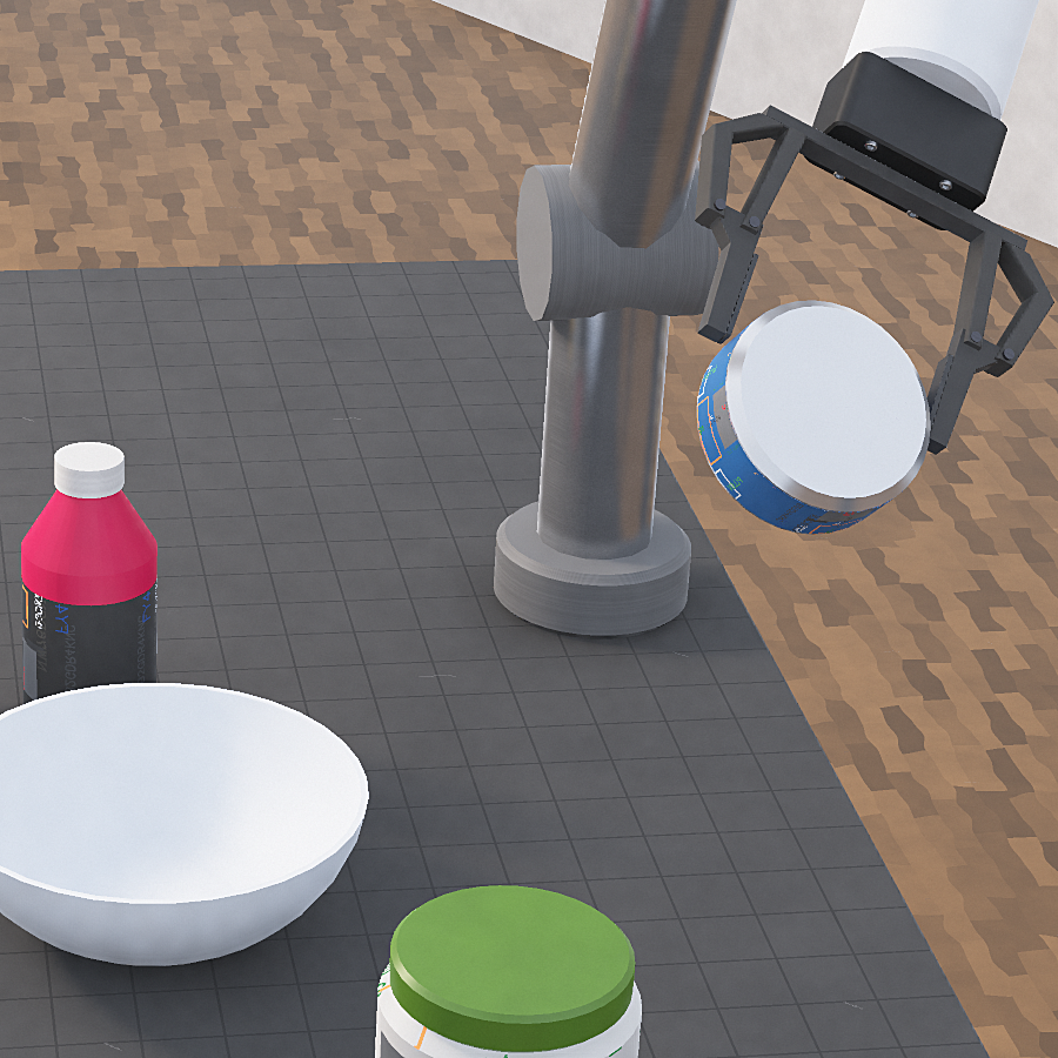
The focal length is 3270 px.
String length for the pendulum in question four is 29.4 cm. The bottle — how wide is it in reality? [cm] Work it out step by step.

Distance from the camera ≈ 142.7 cm
Edge pixels: (21, 573), (156, 573)
Size in pixels = 156 − 21 = 135 px
True size = distance from the camera × size in pixels / focal length = 142.7 × 135 / 3270 = 5.9 cm
